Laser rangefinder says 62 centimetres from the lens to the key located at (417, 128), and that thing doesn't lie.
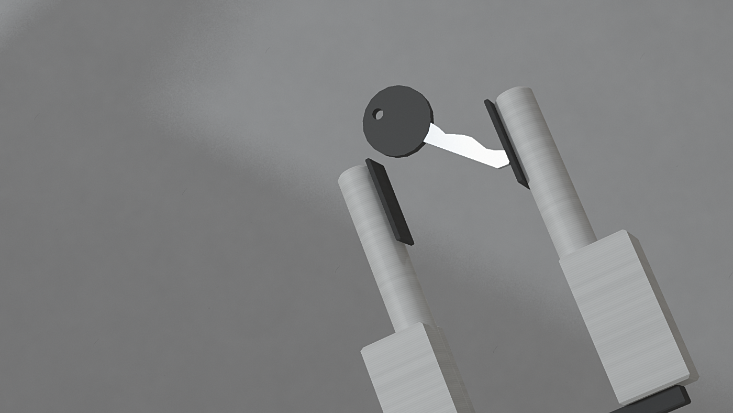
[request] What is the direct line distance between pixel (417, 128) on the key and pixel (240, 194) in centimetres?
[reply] 137
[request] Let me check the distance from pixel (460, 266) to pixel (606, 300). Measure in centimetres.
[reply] 137
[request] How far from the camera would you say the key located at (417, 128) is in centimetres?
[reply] 62
